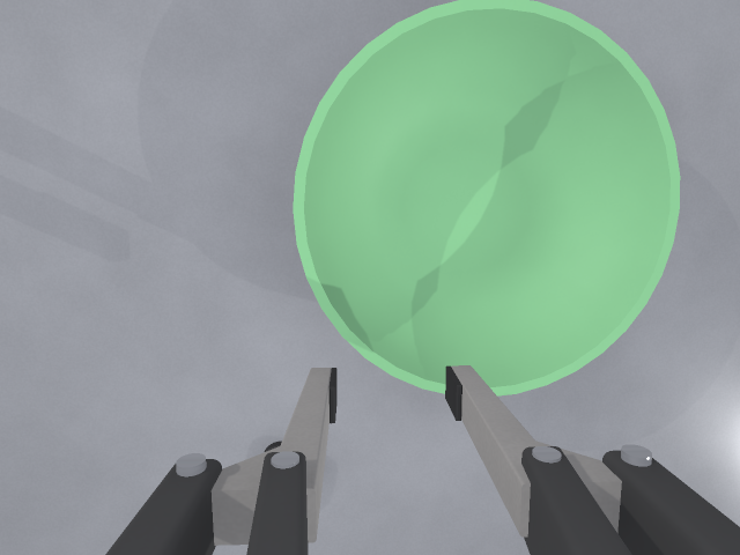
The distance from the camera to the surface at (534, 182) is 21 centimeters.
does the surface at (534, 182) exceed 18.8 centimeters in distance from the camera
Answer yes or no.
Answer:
yes
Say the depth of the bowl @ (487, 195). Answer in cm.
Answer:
about 20.9 centimeters
